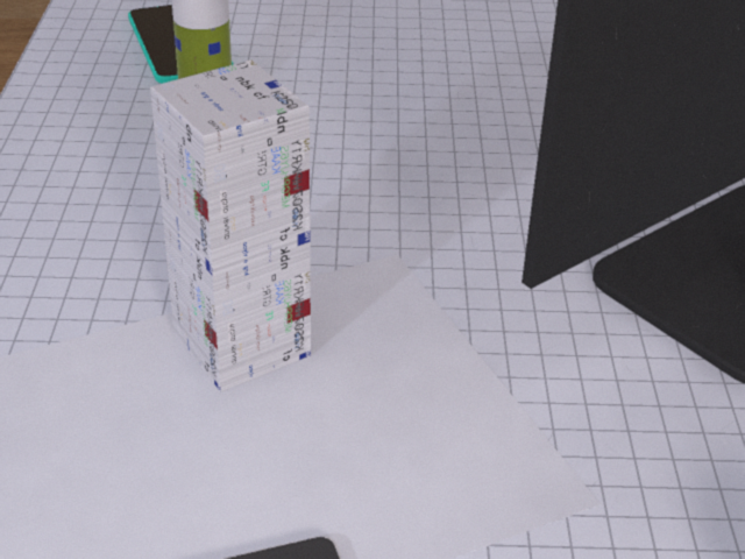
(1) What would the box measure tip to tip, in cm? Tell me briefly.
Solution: Around 20.9 centimetres, longest side.
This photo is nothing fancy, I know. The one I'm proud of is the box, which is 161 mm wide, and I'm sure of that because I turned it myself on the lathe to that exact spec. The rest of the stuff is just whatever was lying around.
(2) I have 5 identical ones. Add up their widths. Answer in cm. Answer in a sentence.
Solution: It works out to 80.5 centimetres.
